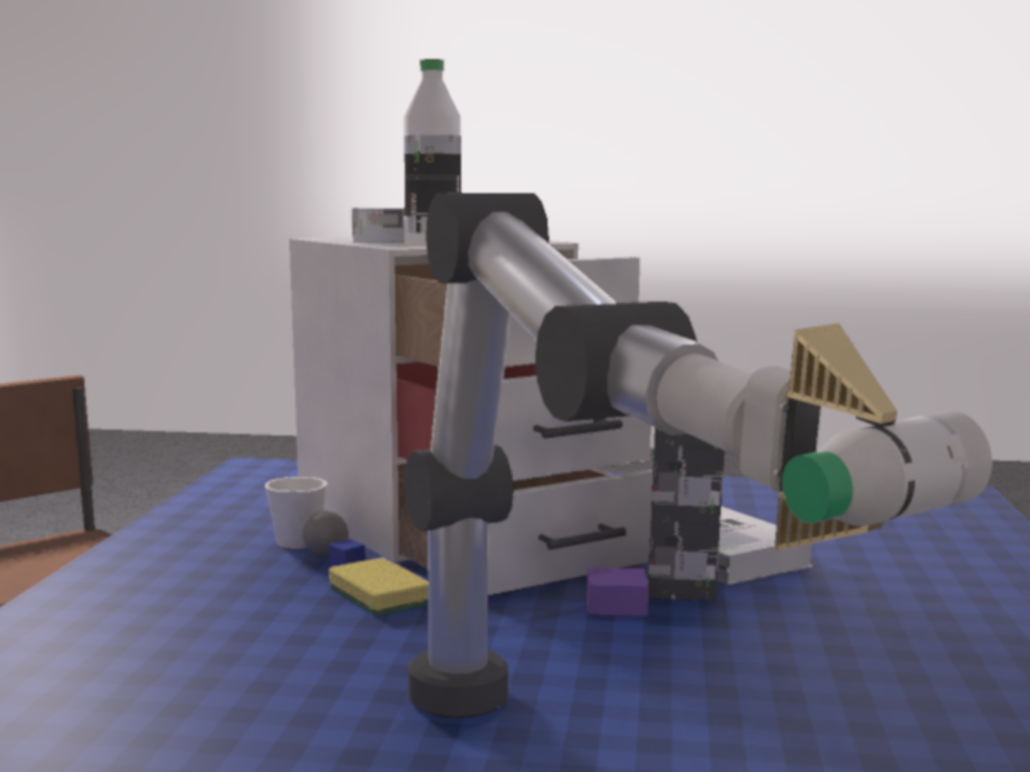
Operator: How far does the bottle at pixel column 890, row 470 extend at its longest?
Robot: The true length of the bottle at pixel column 890, row 470, not its pixel size, is 95 millimeters.
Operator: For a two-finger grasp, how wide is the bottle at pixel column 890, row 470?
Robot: The bottle at pixel column 890, row 470 measures 40 millimeters across.
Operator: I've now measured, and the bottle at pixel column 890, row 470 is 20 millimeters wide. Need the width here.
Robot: The physical width of the bottle at pixel column 890, row 470 comes out to 20 millimeters.
